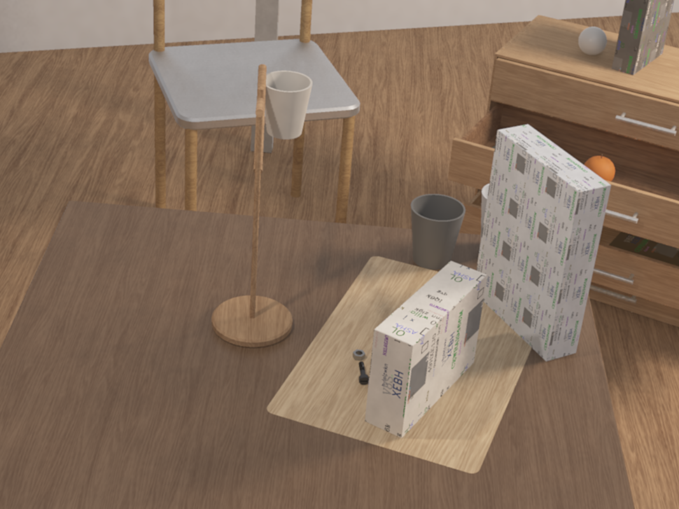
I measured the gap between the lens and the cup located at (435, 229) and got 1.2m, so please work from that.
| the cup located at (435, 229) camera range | 1.2m. |
